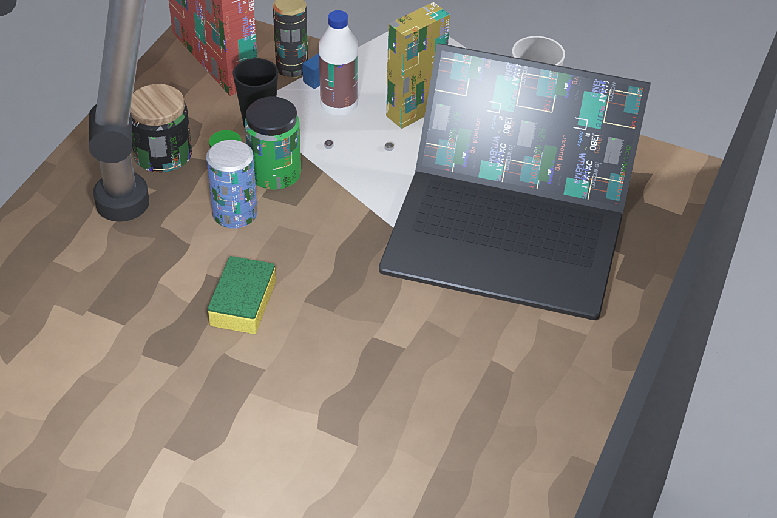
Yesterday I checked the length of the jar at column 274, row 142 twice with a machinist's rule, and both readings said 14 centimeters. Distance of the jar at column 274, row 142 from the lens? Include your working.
True span = 14.0 cm (as stated)
Edge pixels: (271, 96), (274, 189)
Apparent span = sqrt((274 - 271)**2 + (189 - 96)**2) = 93 px
Focal length ~ 1350 px
Depth = focal length * true span / apparent span = 1350 * 14.0 / 93 = 203.2 cm
